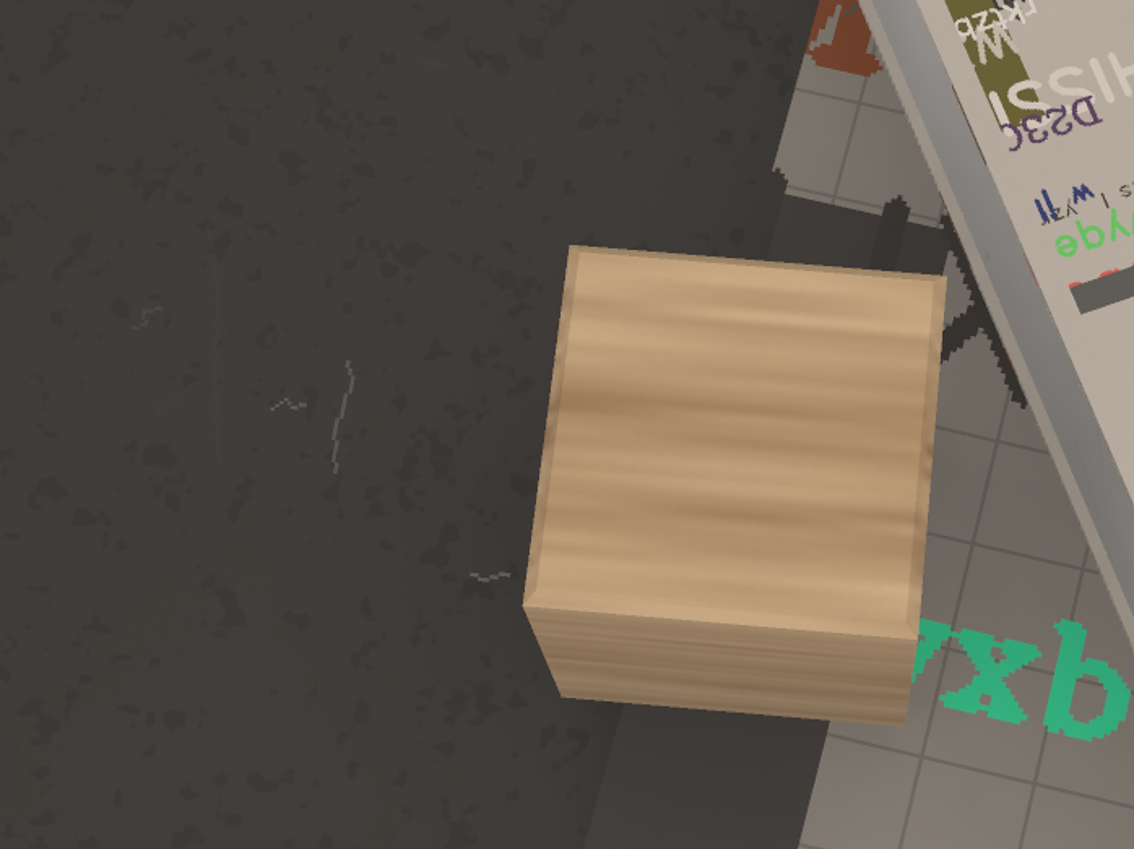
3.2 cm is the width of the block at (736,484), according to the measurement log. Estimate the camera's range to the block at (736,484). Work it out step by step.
Actual size = 3.2 cm, as given
Opposite edges: (541, 468), (928, 501)
Size in pixels = sqrt((928 - 541)^2 + (501 - 468)^2) = 388 px
Focal length: about 2320 px
Distance = focal length * actual size / size in pixels = 2320 * 3.2 / 388 = 19.1 cm
